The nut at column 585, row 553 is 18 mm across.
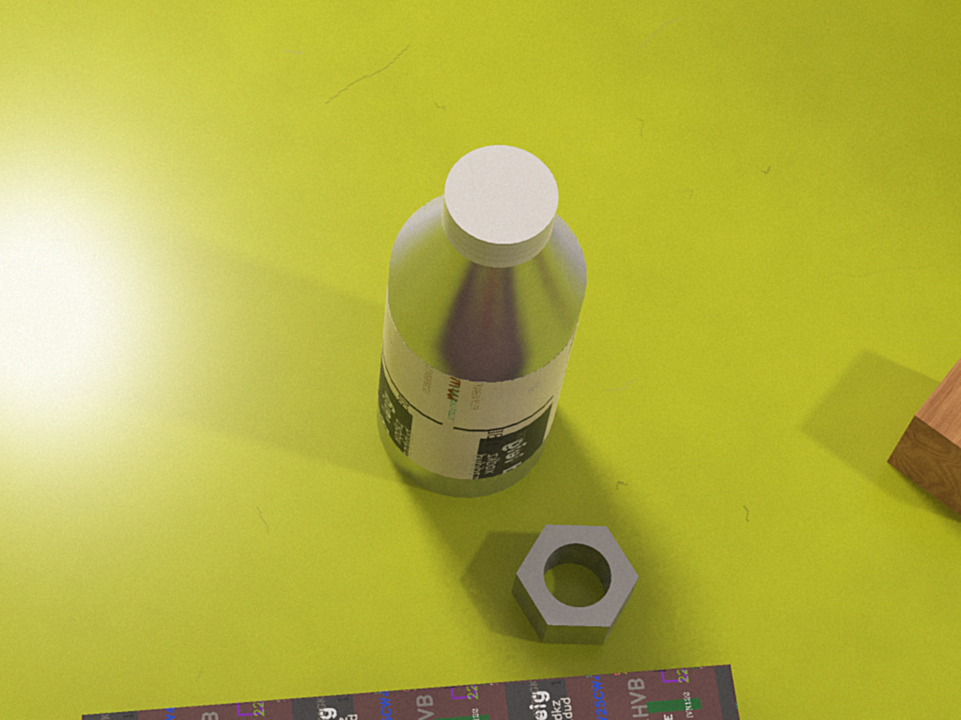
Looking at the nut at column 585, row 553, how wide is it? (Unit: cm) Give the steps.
True size ≈ 1.8 cm (from the question)
There's nothing to calculate: the width is 1.8 cm.
